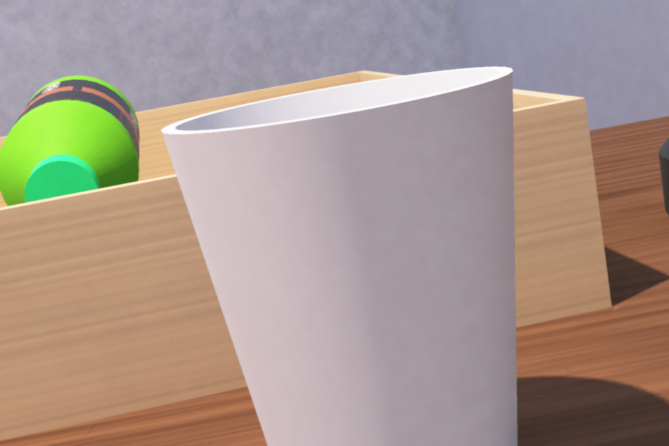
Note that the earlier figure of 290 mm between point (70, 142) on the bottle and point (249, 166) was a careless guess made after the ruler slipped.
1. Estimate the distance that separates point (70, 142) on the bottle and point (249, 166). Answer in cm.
The distance from point (70, 142) on the bottle to point (249, 166) is 26.7 cm.
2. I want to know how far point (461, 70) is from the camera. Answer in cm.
Along the camera's viewing axis, point (461, 70) is 27.2 cm out.
